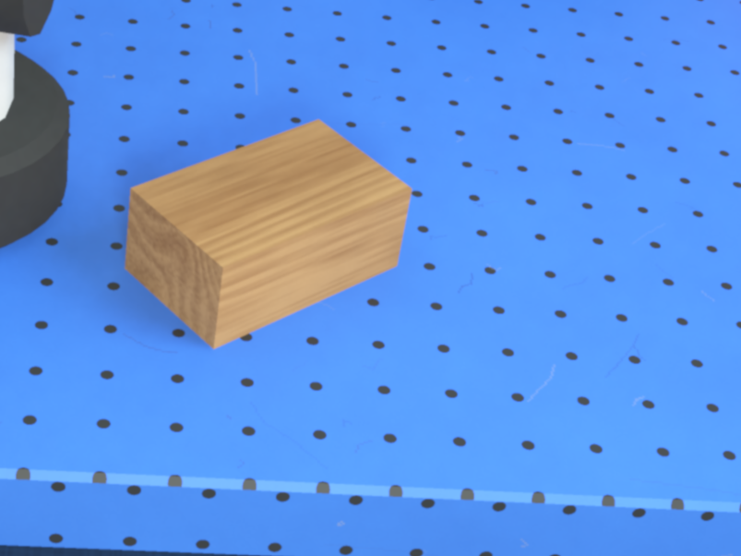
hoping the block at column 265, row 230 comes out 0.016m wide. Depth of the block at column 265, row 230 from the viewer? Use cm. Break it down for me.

True span ≈ 5.5 cm
Edge pixels: (233, 150), (304, 307)
Span in the image = √((304 - 233)² + (307 - 150)²) = 172 px
Focal length ≈ 1650 px
Distance = focal length × true span / span in the image = 1650 × 5.5 / 172 = 52.8 cm
